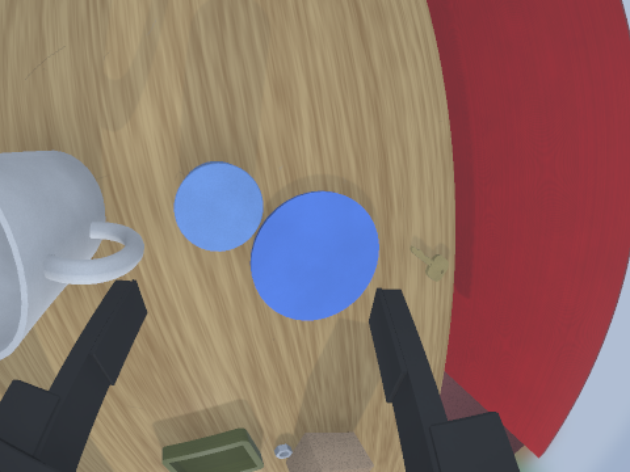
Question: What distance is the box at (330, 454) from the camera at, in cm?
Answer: Estimated at 26 cm.

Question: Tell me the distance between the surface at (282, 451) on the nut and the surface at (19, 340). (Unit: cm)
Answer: It comes to 28 cm.

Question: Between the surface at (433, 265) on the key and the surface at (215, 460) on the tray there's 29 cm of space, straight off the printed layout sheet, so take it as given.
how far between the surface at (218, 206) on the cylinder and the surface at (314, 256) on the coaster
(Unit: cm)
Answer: Straight line: 9 cm.

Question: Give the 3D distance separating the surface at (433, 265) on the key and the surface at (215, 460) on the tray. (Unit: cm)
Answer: The answer is 29 cm.

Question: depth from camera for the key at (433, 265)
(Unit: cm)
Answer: The depth is 27 cm.

